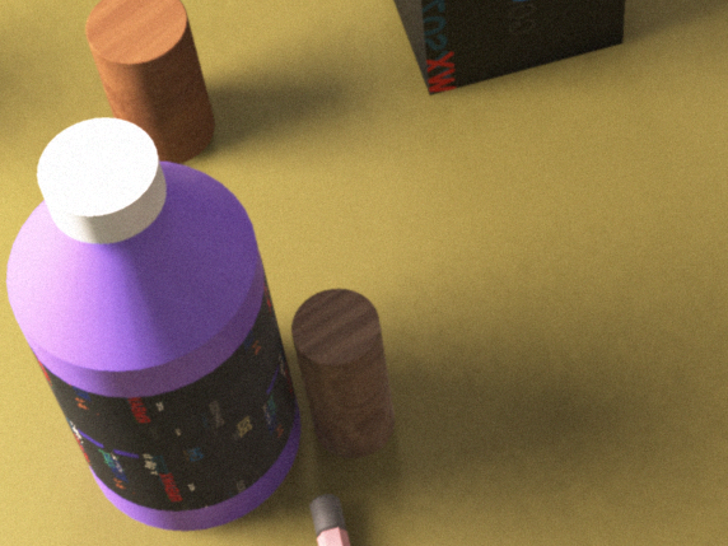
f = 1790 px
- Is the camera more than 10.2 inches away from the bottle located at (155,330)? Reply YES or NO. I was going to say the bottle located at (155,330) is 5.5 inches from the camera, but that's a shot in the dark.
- YES
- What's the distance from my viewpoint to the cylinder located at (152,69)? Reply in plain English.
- The camera is 23.4 inches from the cylinder located at (152,69).
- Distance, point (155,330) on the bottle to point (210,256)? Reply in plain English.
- Around 1 inch.
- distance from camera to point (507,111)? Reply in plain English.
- I'd estimate 25.2 inches.
